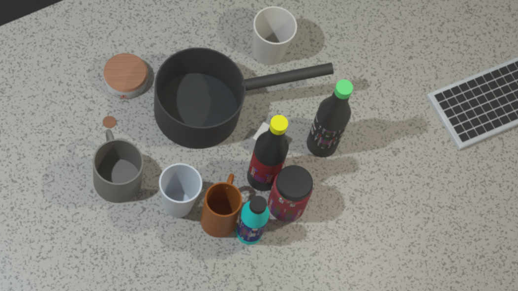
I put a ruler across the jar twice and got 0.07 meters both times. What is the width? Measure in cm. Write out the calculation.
Physical size ≈ 7.0 cm (your figure)
There's nothing to calculate: the width is 7.0 cm.
